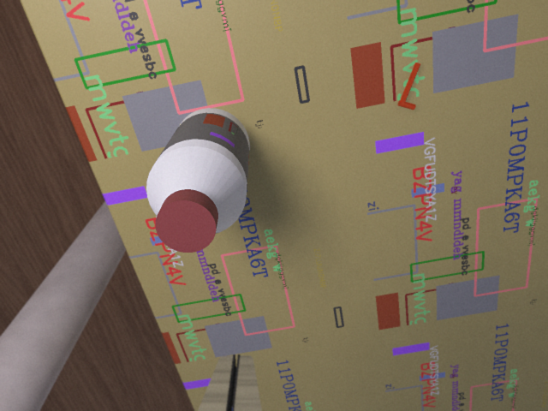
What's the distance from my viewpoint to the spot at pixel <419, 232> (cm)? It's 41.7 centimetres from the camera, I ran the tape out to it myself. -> 41.7 centimetres
